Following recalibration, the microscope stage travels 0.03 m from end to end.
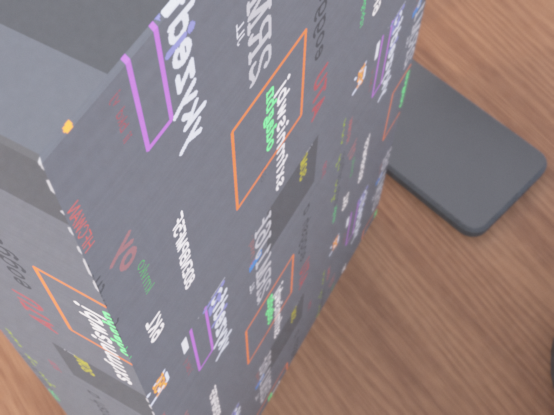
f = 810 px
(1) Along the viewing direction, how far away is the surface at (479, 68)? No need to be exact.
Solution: 0.5 m
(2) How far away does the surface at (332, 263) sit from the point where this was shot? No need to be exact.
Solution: 0.39 m
